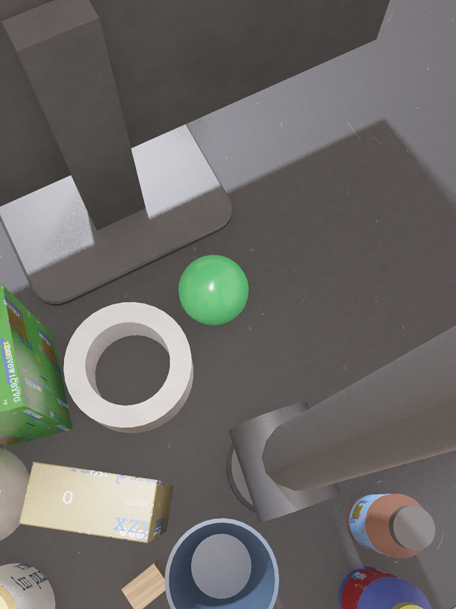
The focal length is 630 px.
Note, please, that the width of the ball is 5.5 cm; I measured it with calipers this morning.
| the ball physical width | 5.5 cm |
